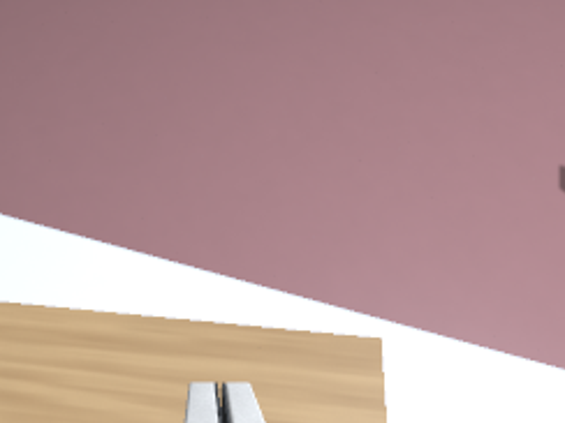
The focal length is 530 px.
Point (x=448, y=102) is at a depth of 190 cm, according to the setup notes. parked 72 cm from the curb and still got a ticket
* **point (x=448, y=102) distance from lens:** 190 cm.
